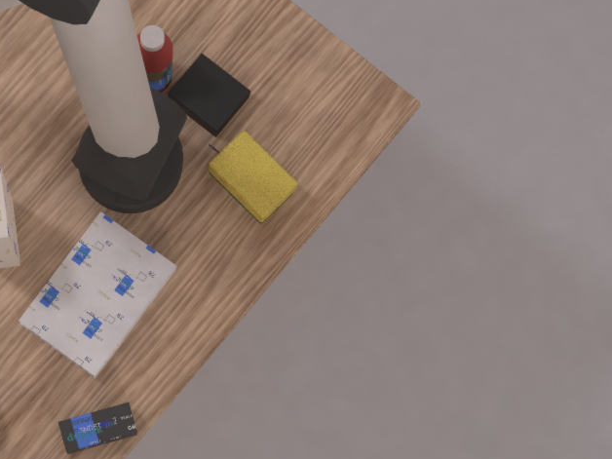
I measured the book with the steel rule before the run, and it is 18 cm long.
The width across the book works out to 12 cm.
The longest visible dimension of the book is 18 cm.
